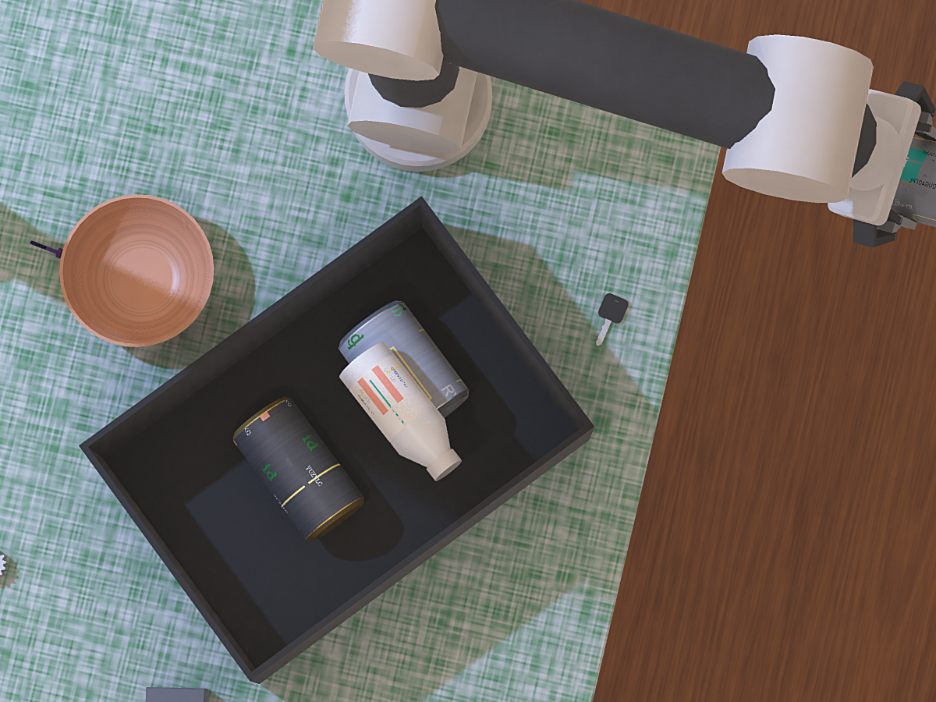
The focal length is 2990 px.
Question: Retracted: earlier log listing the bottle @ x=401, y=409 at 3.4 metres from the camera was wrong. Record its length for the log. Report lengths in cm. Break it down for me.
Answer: Depth ≈ 266.6 cm
Opposite edges: (359, 355), (449, 472)
Apparent size = √((449 - 359)² + (472 - 355)²) = 148 px
Real size = depth × apparent size / focal length = 266.6 × 148 / 2990 = 13.2 cm
